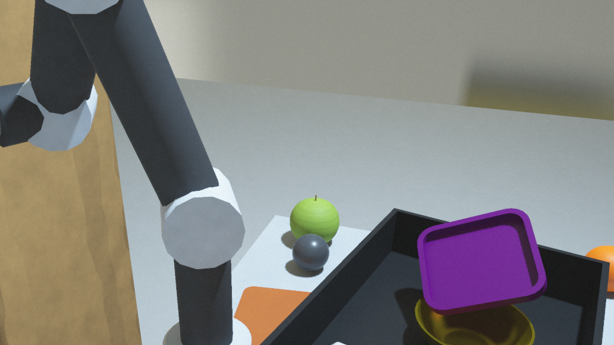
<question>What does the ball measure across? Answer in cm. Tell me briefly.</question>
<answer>My estimate is 5.4 cm.</answer>
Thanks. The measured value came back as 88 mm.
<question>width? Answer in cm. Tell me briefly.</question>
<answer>8.8 cm wide.</answer>
